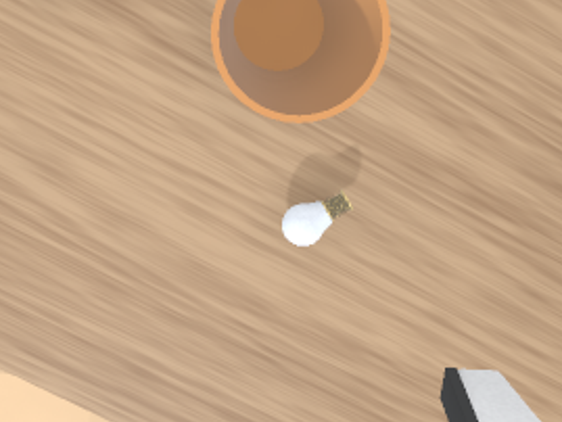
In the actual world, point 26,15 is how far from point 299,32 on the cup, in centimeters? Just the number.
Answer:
13
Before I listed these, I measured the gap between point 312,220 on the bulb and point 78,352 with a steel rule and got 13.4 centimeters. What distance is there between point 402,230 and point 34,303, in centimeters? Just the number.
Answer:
18.3
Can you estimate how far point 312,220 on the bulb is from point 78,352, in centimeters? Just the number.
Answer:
13.4
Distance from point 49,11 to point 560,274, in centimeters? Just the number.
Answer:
27.9
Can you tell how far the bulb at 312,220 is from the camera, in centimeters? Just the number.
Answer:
40.3
